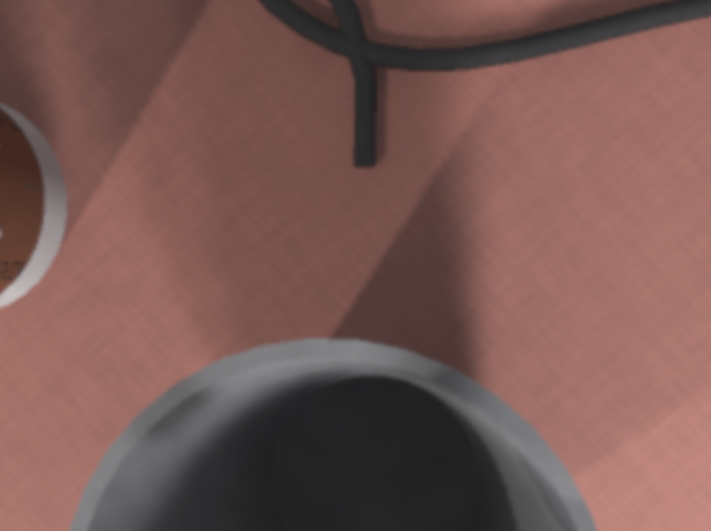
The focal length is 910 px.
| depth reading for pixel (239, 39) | 263 millimetres. |
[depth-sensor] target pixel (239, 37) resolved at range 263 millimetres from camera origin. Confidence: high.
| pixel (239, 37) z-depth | 263 millimetres. |
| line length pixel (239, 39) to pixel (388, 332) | 94 millimetres. |
